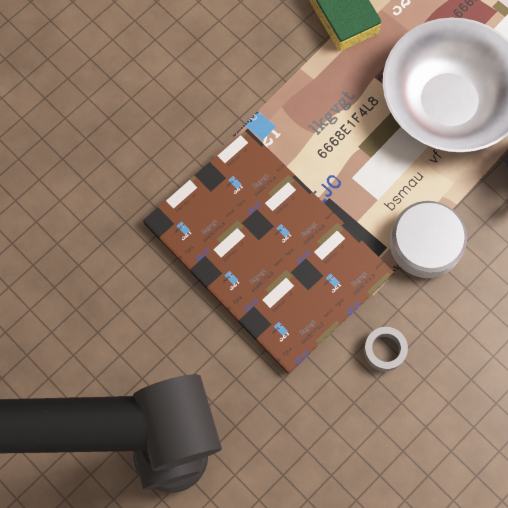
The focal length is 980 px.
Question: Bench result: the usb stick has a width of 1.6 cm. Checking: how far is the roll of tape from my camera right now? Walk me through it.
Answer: True size: about 5.0 cm
Edge pixels: (369, 364), (401, 333)
Size in the image = sqrt((401 - 369)^2 + (364 - 333)^2) = 45 px
Distance = focal length * true size / size in the image = 980 * 5.0 / 45 = 108.9 cm
